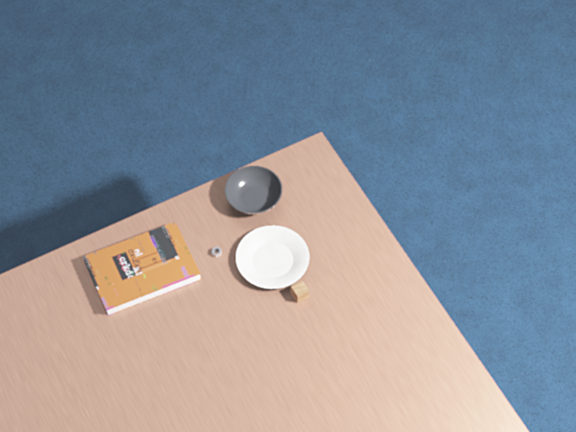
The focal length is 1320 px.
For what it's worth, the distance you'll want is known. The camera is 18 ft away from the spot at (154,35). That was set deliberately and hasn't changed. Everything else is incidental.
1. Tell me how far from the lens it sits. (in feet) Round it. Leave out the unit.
18
